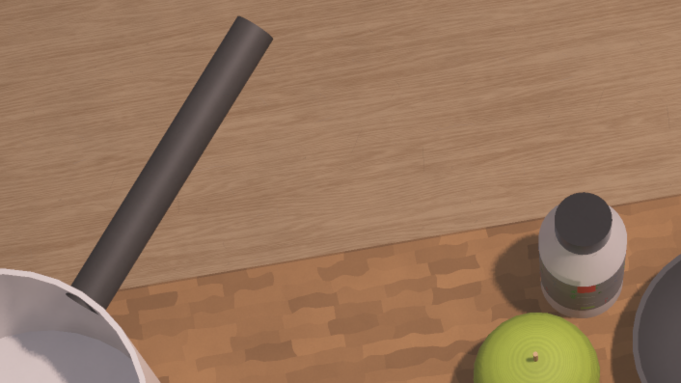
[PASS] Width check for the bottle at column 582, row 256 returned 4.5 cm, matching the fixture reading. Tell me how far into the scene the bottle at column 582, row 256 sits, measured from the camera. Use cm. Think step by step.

True size = 4.5 cm, as given
Opposite edges: (539, 255), (625, 255)
Size in the image = 625 - 539 = 86 px
Focal length ≈ 1720 px
Depth = focal length × true size / size in the image = 1720 × 4.5 / 86 = 90.0 cm
